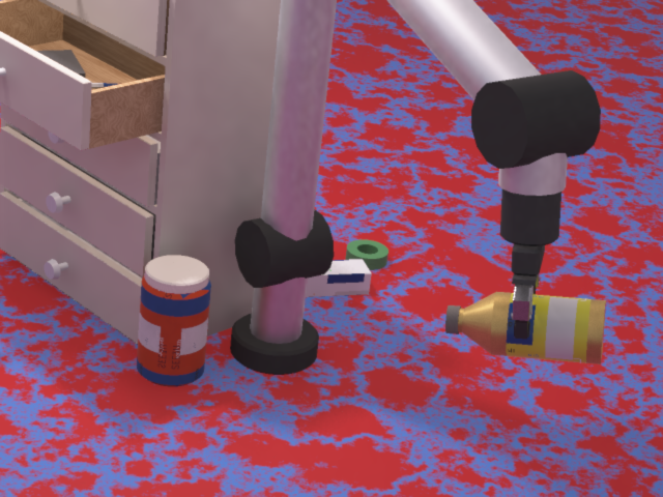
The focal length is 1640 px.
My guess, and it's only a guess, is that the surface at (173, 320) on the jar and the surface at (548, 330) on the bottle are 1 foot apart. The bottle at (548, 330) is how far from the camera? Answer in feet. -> 5.5
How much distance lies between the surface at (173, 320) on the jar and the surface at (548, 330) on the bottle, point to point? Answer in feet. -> 1.8
